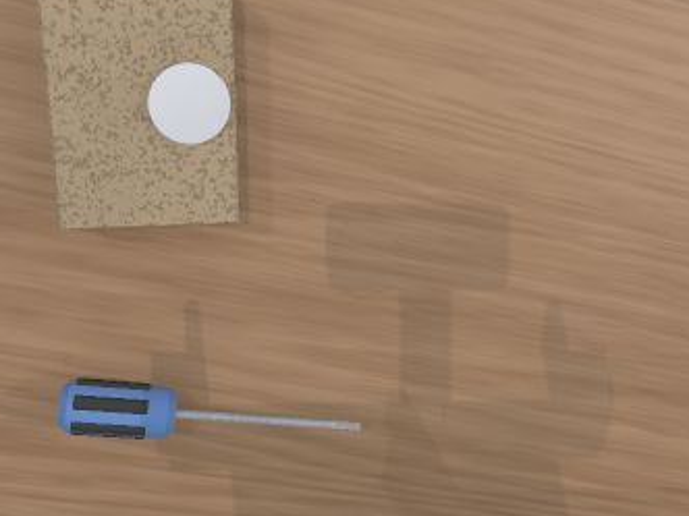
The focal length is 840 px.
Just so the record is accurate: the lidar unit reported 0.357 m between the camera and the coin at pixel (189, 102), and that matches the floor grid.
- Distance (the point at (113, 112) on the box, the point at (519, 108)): 0.199 m
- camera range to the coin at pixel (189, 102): 0.357 m
